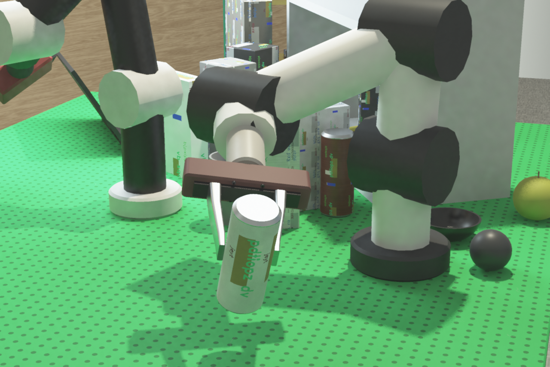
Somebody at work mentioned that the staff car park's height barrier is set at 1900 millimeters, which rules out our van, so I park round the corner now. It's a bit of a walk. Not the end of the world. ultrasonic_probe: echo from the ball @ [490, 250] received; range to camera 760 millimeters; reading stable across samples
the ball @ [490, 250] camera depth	760 millimeters
